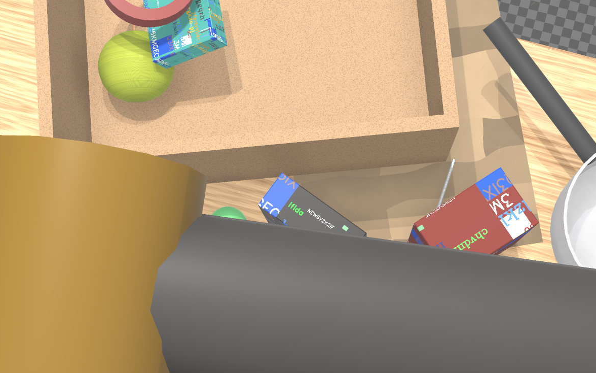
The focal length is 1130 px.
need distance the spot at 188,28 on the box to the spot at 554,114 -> 15 inches
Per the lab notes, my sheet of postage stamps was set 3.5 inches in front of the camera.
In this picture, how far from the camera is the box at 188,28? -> 45.9 inches
